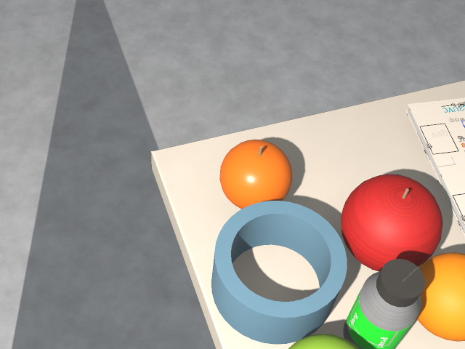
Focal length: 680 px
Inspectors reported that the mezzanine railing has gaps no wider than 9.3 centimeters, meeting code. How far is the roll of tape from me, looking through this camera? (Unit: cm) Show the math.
Physical size: about 9.7 cm
Opposite edges: (215, 245), (335, 298)
Size in pixels = sqrt((335 - 215)^2 + (298 - 245)^2) = 131 px
Depth = focal length * physical size / size in pixels = 680 * 9.7 / 131 = 50.4 cm
